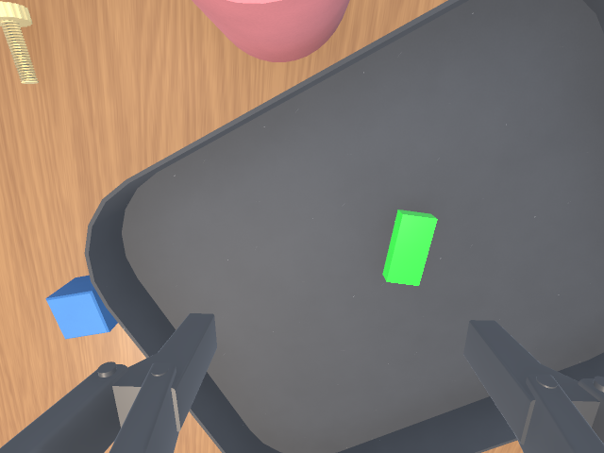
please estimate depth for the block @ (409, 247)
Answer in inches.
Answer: 8 inches
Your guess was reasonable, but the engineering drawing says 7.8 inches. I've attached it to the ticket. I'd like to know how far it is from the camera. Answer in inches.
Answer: 7.8 inches
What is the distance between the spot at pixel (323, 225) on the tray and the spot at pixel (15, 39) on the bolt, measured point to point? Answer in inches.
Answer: 7.3 inches
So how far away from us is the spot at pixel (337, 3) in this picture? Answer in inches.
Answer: 4.5 inches
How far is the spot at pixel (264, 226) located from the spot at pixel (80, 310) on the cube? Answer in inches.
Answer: 4.6 inches
